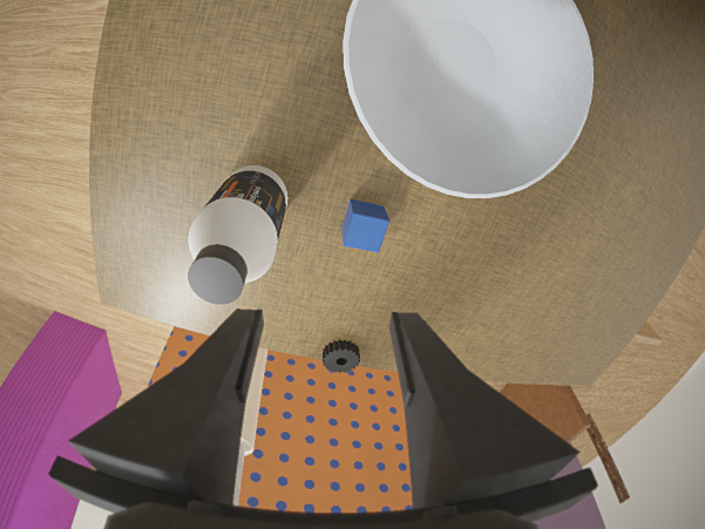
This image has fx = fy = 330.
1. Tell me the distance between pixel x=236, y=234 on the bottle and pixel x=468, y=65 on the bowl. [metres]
0.205
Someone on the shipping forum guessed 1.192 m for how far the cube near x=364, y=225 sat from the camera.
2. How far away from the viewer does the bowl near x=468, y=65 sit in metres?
0.207
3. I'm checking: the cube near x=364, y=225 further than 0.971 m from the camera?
No.
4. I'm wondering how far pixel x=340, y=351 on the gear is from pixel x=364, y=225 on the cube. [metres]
0.154
